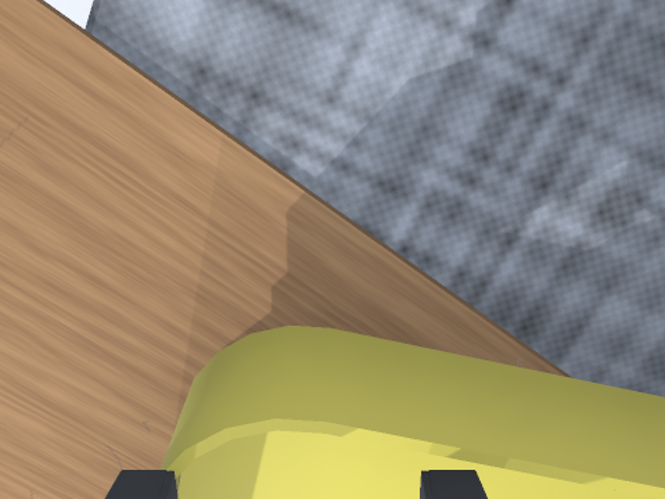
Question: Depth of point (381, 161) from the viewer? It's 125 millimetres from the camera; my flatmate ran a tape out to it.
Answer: 125 millimetres

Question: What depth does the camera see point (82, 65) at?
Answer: 116 millimetres

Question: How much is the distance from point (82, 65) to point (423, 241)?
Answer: 71 millimetres

